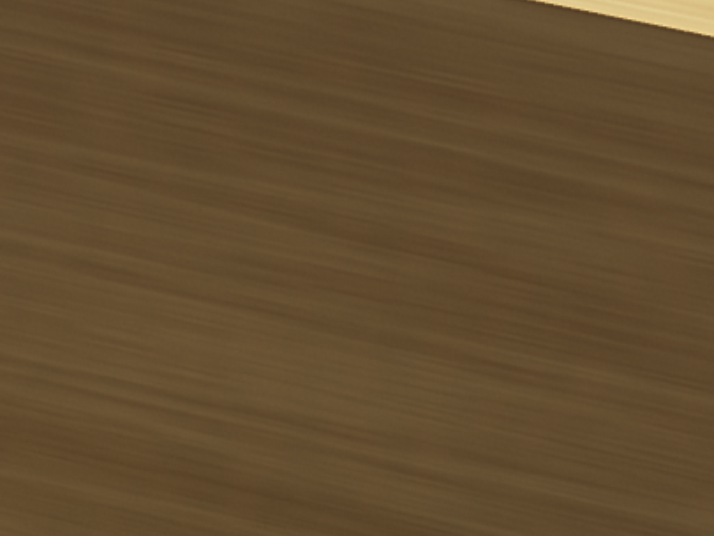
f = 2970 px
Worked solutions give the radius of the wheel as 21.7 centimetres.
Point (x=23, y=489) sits 69.9 centimetres from the camera.
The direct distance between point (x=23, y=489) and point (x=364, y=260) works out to 13.3 centimetres.
